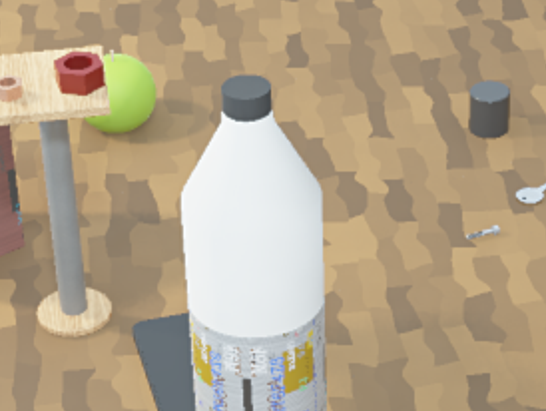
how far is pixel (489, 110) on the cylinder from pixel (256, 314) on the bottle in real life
0.5 m
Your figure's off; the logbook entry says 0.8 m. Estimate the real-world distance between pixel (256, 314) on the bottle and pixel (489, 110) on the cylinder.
0.8 m
